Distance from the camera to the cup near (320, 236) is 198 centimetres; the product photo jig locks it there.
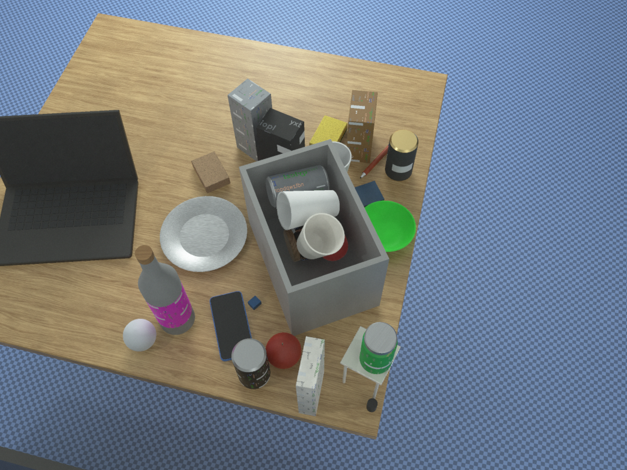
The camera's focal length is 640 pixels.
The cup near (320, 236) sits 198 centimetres from the camera.
